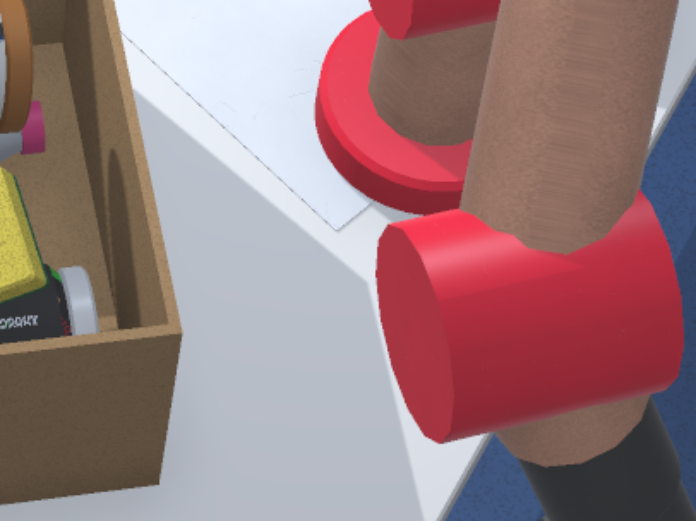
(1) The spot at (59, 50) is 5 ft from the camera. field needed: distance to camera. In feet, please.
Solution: 5 ft.
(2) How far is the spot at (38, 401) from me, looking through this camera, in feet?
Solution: 4.4 ft.
